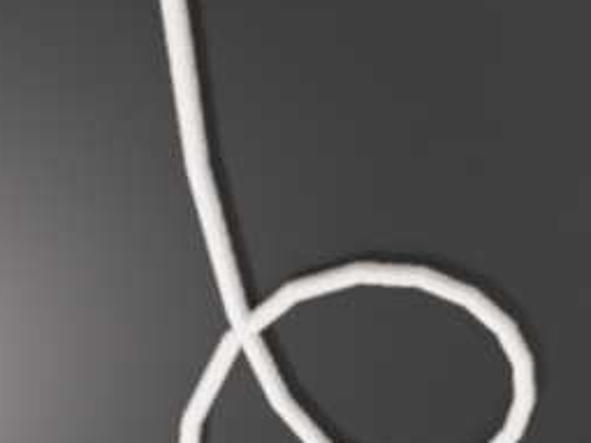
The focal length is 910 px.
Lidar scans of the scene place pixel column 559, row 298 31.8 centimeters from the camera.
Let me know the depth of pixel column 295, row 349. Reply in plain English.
It's 32.8 centimeters away.
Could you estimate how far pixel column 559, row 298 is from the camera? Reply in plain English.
The stated value is 31.8 centimeters.
